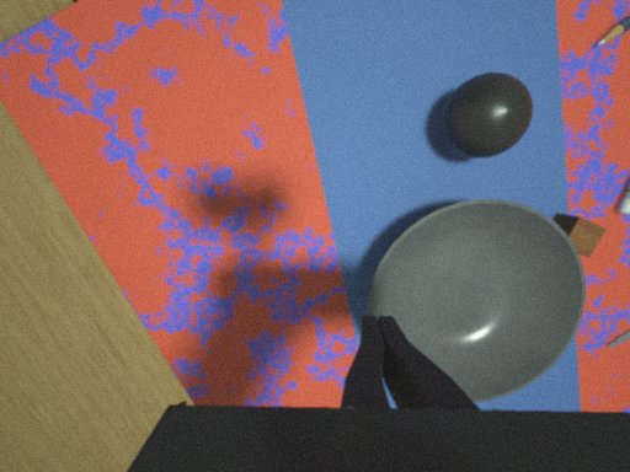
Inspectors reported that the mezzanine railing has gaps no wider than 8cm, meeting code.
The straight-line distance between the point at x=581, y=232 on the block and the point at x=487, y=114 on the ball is 13.8cm.
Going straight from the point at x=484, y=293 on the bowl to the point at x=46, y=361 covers 146.9cm.
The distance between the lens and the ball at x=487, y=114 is 21.1cm.
